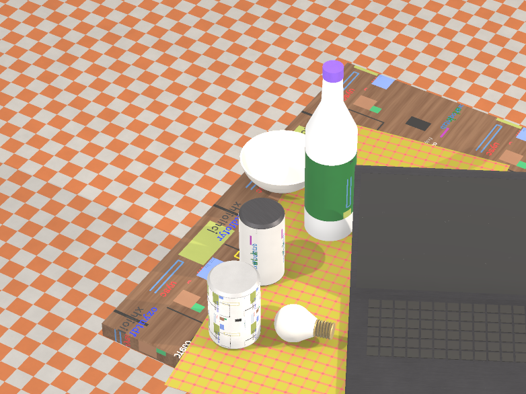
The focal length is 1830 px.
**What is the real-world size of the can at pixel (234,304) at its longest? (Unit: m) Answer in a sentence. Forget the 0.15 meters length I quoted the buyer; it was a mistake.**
The overall length of the can at pixel (234,304) works out to 0.13 meters.

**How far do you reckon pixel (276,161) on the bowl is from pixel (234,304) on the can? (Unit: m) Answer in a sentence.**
Measured in 3D, the distance from pixel (276,161) on the bowl to pixel (234,304) on the can is 0.42 meters.

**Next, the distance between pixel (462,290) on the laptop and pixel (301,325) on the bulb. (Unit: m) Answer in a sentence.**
The 3D distance between pixel (462,290) on the laptop and pixel (301,325) on the bulb comes to 0.25 meters.

